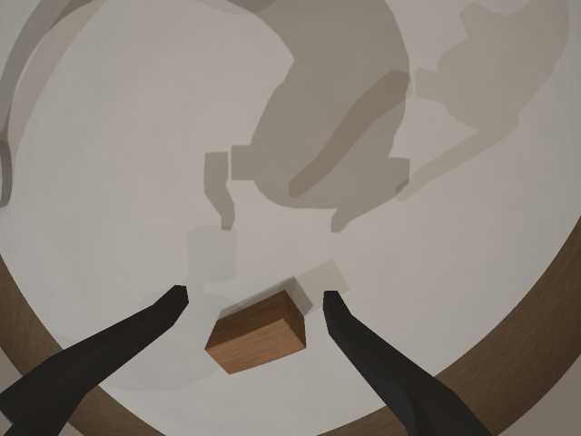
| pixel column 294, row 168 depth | 6.1 inches |
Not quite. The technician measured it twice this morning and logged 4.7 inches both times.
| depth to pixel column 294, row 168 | 4.7 inches |
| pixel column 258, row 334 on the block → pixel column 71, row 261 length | 6.3 inches |
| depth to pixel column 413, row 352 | 5.9 inches |
